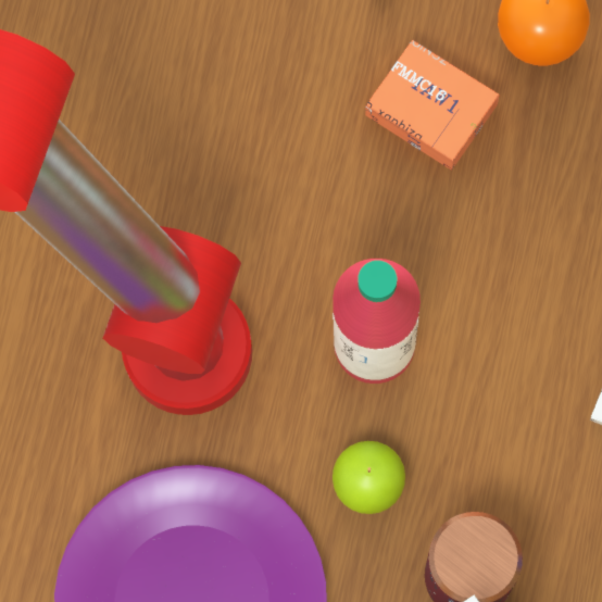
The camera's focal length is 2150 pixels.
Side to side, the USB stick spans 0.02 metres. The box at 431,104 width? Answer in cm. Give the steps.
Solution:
Depth ≈ 186.2 cm
Opposite edges: (387, 76), (477, 133)
Size in the image = √((477 − 387)² + (133 − 76)²) = 107 px
Real size = depth × size in the image / focal length = 186.2 × 107 / 2150 = 9.3 cm
